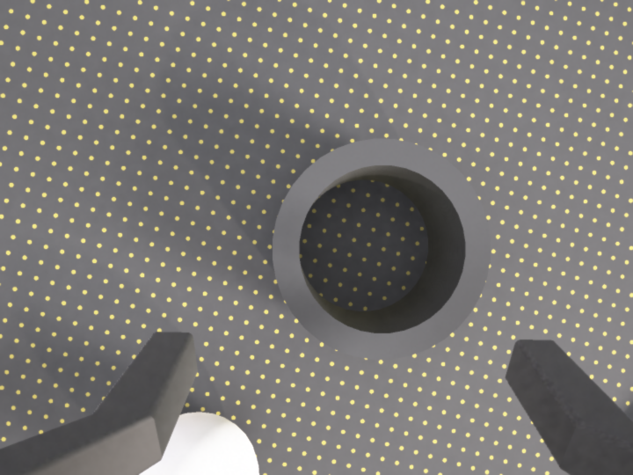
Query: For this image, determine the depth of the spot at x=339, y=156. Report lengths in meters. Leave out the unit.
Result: 0.169
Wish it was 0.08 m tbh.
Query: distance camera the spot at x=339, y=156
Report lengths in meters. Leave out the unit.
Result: 0.169
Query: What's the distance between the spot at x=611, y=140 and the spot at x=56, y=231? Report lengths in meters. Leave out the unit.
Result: 0.324
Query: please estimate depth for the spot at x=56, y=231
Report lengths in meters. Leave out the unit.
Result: 0.209
